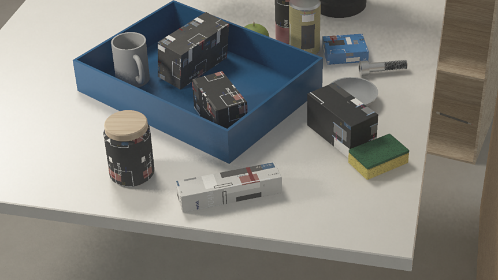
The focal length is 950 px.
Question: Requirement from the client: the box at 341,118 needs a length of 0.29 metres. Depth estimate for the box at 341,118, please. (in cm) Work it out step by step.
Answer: Real span ~ 14.7 cm
Endpoints: (309, 93), (369, 141)
Apparent span = sqrt((369 - 309)**2 + (141 - 93)**2) = 77 px
Depth = focal length * real span / apparent span = 950 * 14.7 / 77 = 181.4 cm
